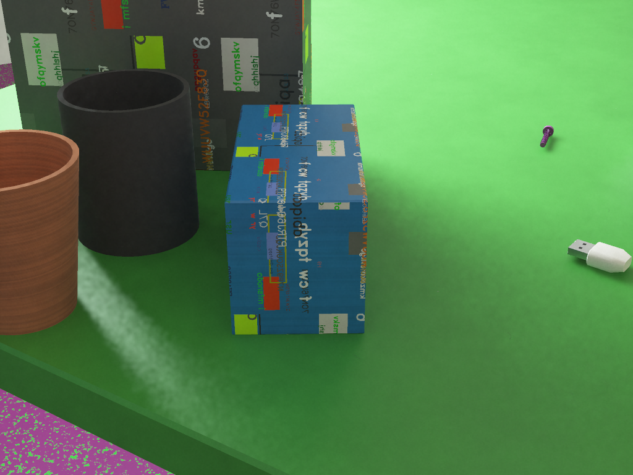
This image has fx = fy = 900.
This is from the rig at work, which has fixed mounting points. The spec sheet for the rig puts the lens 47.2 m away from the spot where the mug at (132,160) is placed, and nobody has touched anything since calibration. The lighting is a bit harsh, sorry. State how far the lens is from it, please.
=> It looks closer to 47.2cm, so I'd double-check that 47.2 m.
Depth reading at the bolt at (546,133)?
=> 63.9cm
